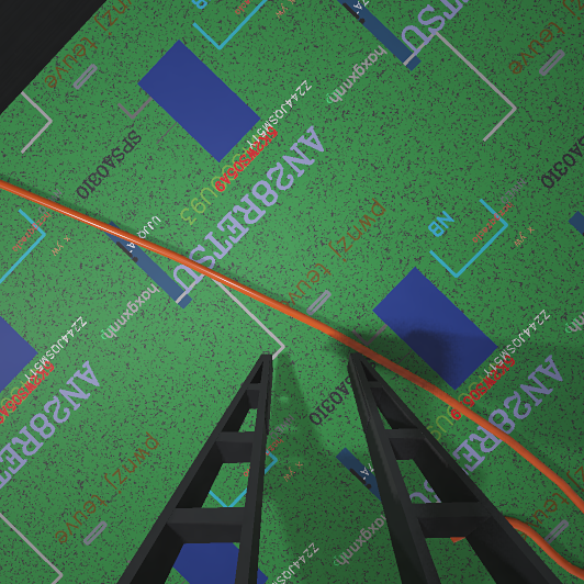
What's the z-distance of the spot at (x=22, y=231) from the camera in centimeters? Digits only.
14.8
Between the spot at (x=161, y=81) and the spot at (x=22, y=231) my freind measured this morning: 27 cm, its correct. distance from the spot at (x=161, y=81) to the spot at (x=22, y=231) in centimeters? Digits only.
27
